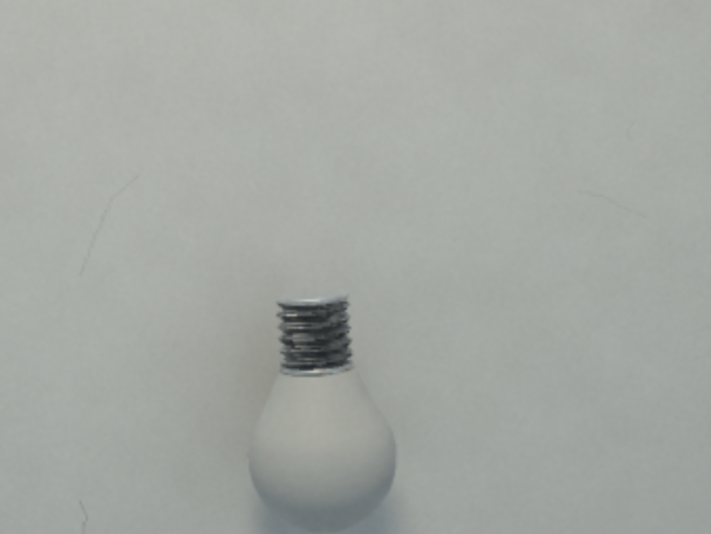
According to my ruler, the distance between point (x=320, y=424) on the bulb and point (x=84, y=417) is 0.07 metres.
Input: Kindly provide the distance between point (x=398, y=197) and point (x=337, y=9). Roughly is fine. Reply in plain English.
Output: It comes to 0.06 metres.
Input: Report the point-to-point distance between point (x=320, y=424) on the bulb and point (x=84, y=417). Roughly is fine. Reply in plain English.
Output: Straight line: 0.07 metres.
